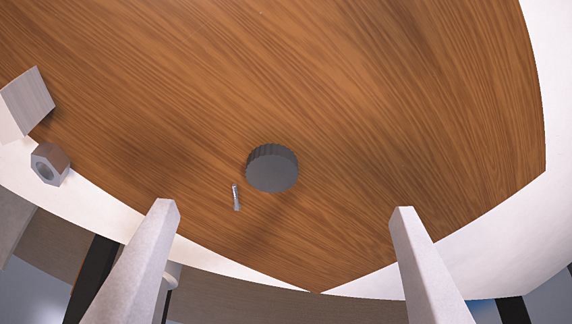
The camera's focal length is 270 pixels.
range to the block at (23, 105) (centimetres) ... 12
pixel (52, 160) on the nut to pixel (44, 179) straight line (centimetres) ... 3
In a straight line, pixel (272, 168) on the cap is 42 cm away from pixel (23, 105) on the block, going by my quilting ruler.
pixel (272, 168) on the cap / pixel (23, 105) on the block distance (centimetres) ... 42
